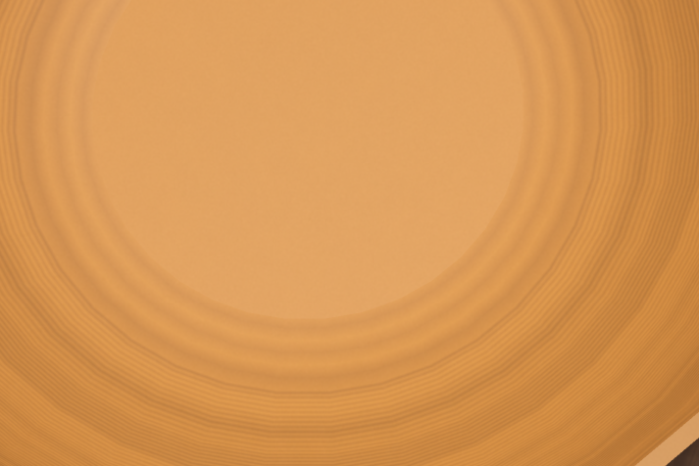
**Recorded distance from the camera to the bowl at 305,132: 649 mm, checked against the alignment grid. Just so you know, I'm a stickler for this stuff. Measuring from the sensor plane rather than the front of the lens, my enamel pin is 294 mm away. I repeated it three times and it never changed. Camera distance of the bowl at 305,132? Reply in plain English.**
The distance between the lens and the bowl at 305,132 is 649 mm.

